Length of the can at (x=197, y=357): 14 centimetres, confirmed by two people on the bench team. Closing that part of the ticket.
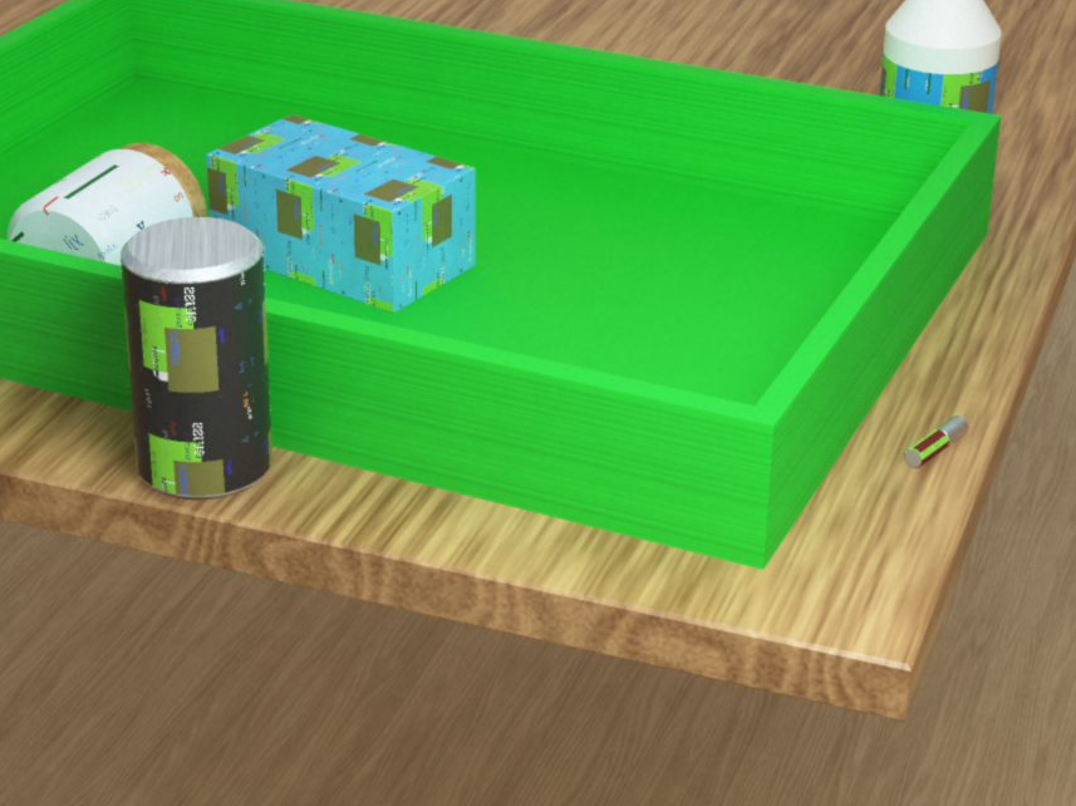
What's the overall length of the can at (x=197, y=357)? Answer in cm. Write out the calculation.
True span = 14.0 cm (given)
So the length is 14.0 cm.
